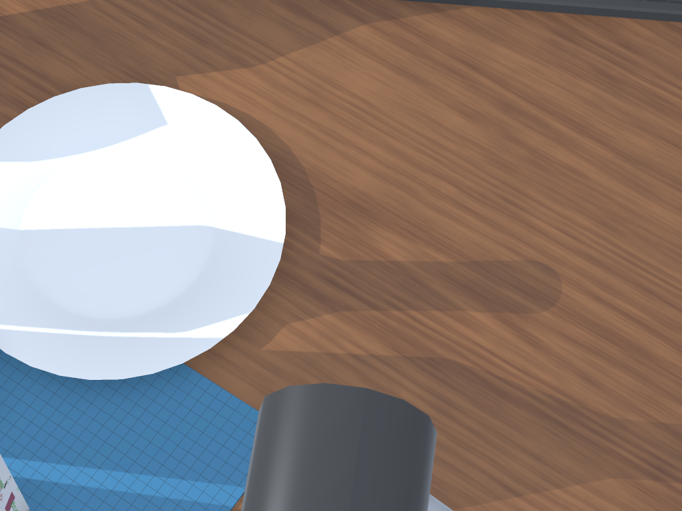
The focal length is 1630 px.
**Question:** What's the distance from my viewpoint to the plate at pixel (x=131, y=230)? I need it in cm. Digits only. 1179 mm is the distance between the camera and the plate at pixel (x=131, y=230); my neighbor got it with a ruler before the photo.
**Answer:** 117.9

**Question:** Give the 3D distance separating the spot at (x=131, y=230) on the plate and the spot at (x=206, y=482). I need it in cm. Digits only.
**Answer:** 20.2

